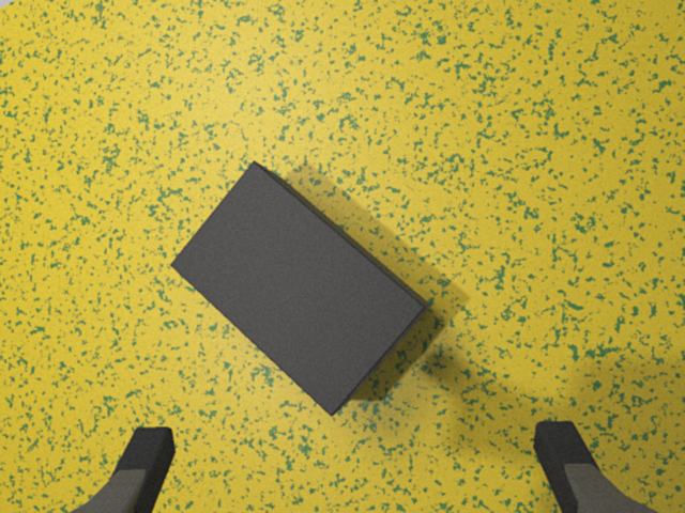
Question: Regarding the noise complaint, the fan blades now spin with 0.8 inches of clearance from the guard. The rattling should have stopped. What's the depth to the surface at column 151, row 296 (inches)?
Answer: I'd estimate 12 inches.

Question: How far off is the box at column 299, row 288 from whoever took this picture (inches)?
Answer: About 9.7 inches from the camera.

